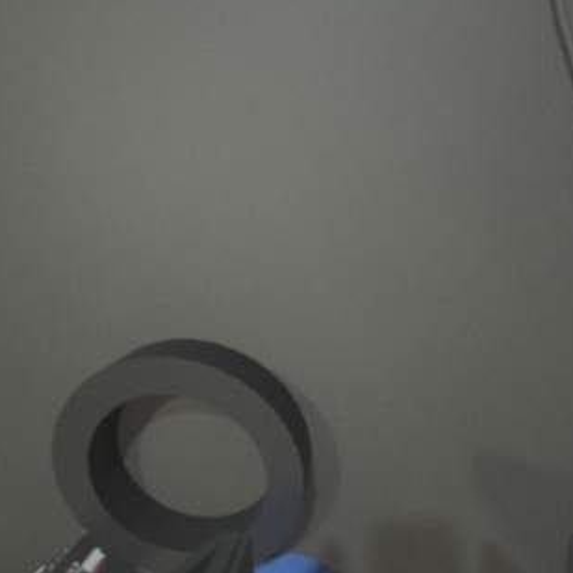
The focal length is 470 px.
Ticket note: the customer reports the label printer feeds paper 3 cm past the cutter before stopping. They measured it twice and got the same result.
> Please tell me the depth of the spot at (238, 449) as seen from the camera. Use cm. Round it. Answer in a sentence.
The distance between the lens and the spot at (238, 449) is 21 cm.
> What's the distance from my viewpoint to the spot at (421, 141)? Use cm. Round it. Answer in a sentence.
Seen from the camera, the spot at (421, 141) lies at a depth of 18 cm.
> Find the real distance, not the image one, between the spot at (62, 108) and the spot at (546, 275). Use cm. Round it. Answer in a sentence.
The Euclidean distance from the spot at (62, 108) to the spot at (546, 275) measures 19 cm.
